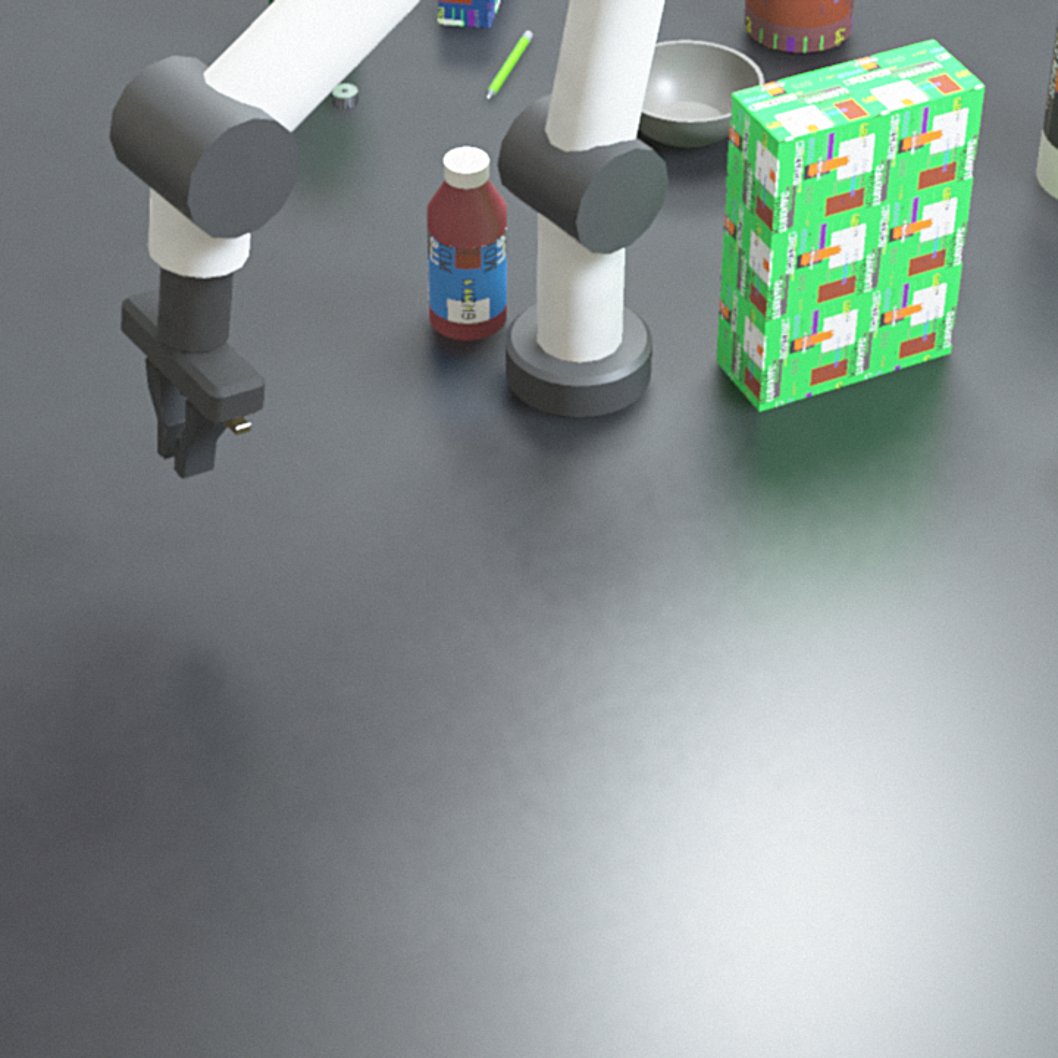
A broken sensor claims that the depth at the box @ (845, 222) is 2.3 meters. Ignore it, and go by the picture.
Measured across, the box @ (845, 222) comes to 0.17 meters.
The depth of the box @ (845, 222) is 1.9 meters.
